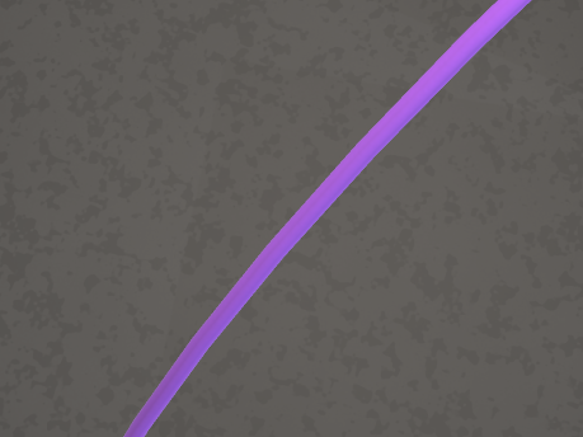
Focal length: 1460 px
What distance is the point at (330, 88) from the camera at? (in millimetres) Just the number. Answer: 448
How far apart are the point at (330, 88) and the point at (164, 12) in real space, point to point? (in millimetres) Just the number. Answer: 58
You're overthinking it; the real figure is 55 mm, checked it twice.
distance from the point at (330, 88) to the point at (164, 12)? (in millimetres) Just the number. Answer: 55
